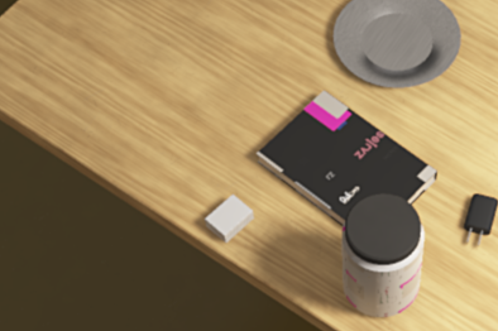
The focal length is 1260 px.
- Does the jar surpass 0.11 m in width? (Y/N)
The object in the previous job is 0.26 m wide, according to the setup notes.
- N
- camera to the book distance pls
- about 1.45 m
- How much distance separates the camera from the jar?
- about 1.26 m
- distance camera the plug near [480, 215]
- about 1.42 m
